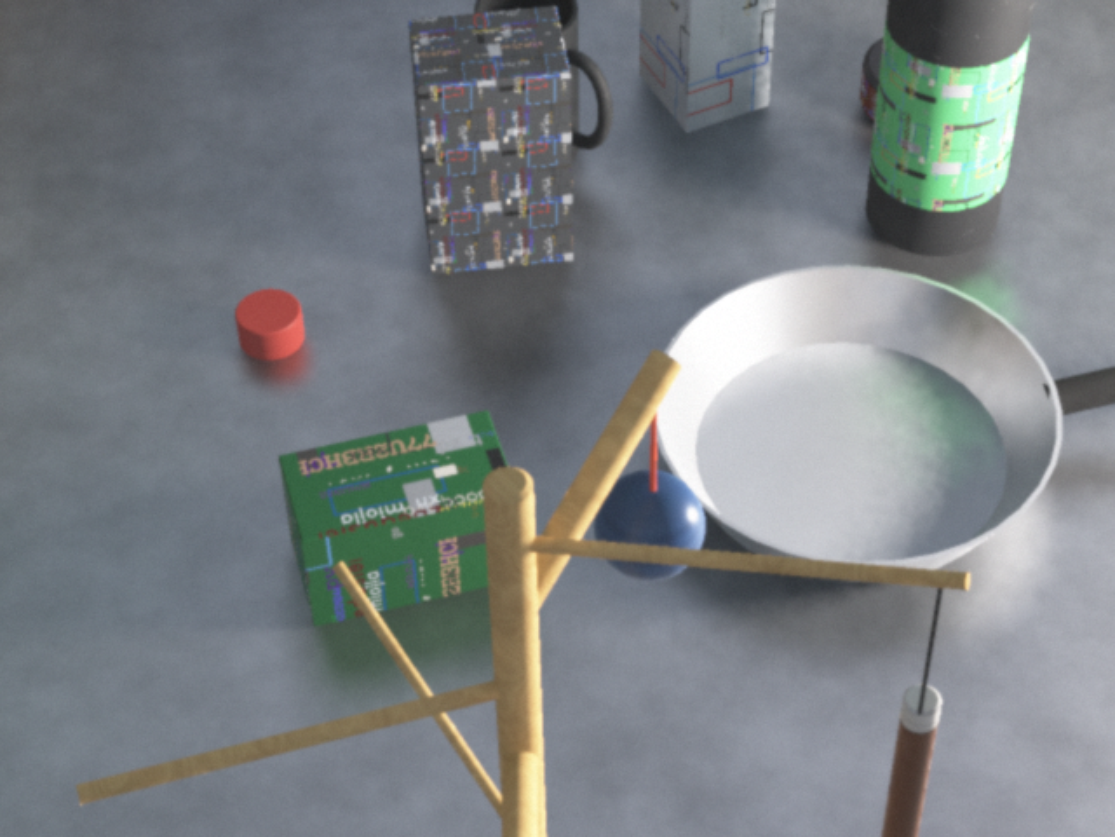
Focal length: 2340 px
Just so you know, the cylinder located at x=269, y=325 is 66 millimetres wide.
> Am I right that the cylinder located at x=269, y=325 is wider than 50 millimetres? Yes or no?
yes
